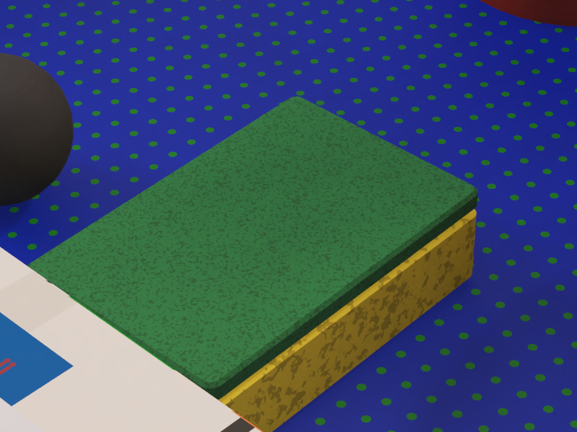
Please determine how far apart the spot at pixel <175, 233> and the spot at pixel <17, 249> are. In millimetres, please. 64
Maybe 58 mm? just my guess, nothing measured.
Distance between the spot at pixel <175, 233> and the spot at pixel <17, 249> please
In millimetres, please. 64
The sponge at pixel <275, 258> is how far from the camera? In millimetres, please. 463
